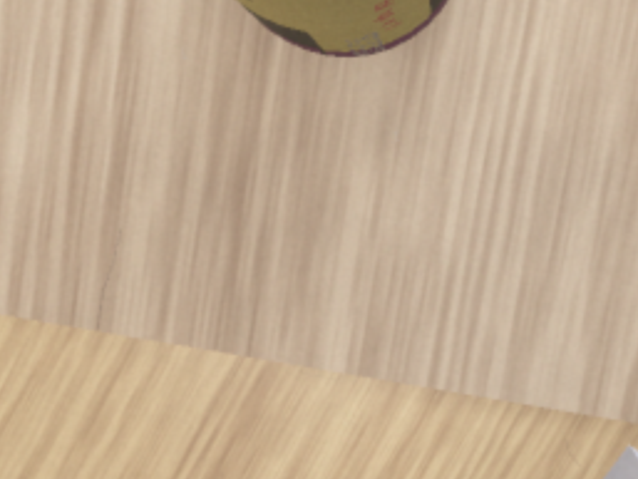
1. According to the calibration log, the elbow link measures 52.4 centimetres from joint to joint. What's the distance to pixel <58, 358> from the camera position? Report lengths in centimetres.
26.9 centimetres
